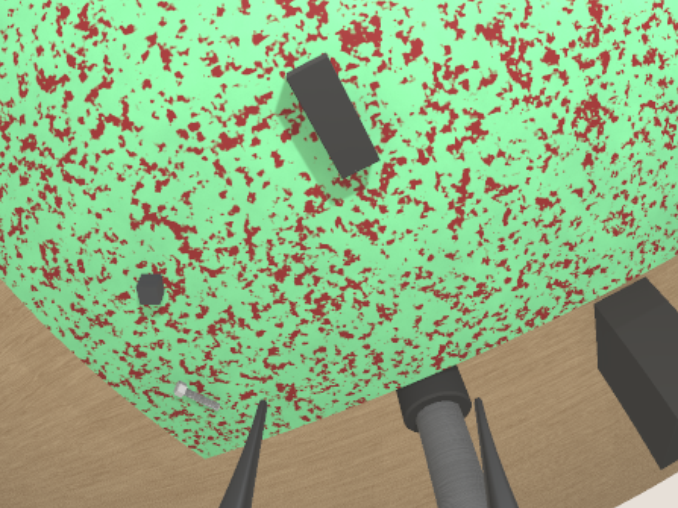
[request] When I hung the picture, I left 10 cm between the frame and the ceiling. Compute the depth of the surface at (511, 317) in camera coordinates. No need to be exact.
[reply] approximately 46 cm
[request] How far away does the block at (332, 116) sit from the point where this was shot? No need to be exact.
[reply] approximately 30 cm
